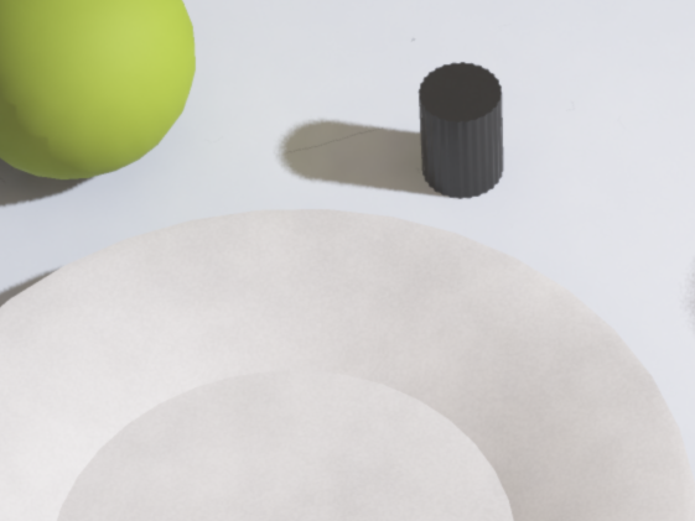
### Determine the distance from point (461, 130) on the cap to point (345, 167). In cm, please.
3.9 cm

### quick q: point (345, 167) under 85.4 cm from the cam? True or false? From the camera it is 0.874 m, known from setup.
false

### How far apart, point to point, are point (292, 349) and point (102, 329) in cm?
4.6 cm

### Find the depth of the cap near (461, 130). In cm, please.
84.6 cm

